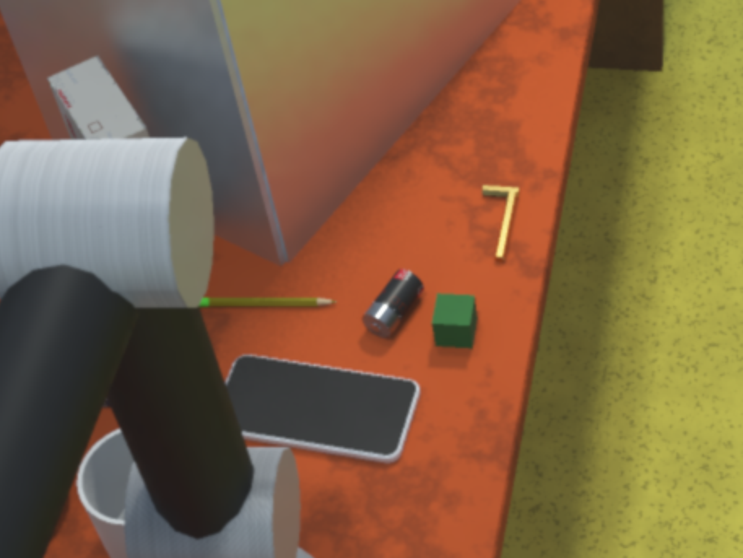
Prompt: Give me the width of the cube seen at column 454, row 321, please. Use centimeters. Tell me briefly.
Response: 3 cm

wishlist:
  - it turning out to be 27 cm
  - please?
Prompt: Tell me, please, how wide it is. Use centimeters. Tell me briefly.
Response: Maybe 3 cm.

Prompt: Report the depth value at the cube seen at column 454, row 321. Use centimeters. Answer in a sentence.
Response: The camera is 122 cm from the cube seen at column 454, row 321.

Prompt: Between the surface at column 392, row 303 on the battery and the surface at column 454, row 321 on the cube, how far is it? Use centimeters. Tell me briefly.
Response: Somewhere around 5 cm.

